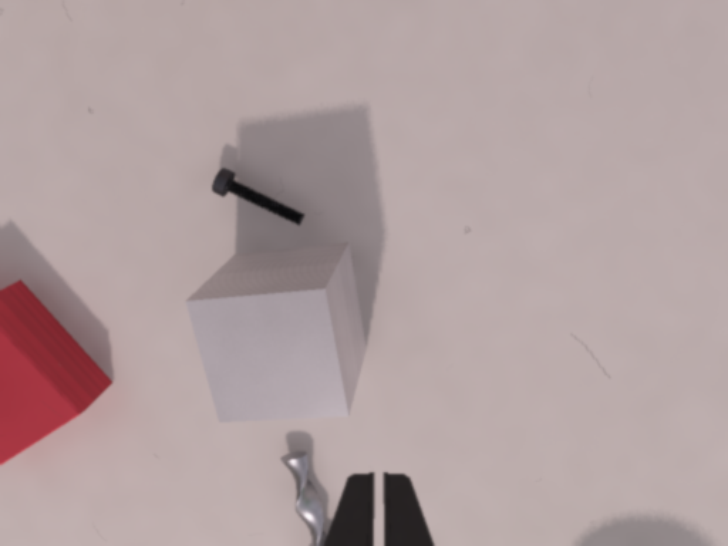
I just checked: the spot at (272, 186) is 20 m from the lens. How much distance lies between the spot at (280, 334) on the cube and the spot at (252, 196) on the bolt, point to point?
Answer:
About 5.3 cm, straight-line.
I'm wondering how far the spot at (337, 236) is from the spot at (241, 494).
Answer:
It comes to 13.1 cm.
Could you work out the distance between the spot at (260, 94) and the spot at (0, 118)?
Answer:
I'd say 9.8 cm.
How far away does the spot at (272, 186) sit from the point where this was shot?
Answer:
20 m can't be right. It looks like about 19.9 cm.
